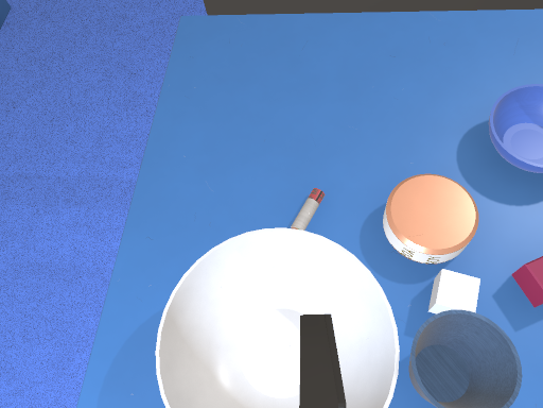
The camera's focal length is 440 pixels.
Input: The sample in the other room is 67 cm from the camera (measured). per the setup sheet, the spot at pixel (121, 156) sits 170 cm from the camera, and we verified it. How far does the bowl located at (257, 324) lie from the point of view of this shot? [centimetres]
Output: 46.2 cm.
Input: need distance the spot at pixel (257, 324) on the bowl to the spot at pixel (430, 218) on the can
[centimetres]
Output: 21 cm.
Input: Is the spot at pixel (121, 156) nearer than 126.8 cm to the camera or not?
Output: No.
